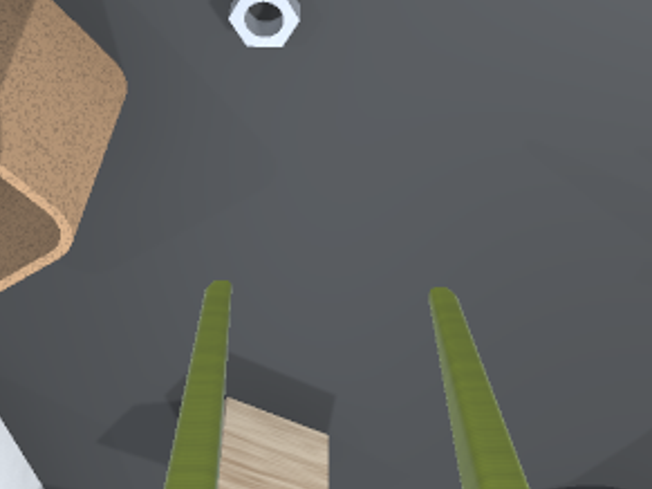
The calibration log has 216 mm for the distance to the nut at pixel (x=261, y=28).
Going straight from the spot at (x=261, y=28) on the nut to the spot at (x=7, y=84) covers 79 mm.
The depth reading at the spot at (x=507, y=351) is 355 mm.
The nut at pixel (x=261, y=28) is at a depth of 216 mm.
